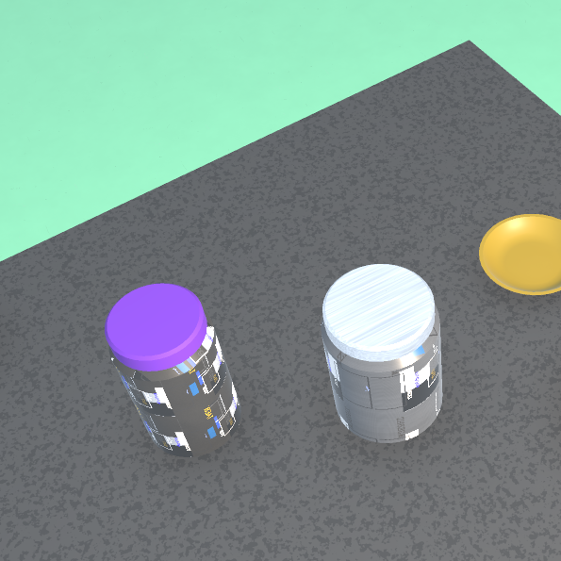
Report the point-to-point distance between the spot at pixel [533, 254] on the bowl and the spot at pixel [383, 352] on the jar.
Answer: roughly 22.8 centimetres
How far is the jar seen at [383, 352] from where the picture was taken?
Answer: roughly 59.7 centimetres
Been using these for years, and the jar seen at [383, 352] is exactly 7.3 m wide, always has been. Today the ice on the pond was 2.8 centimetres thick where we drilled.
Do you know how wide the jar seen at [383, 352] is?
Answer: 7.3 m can't be right. It looks like about 7.3 centimetres.
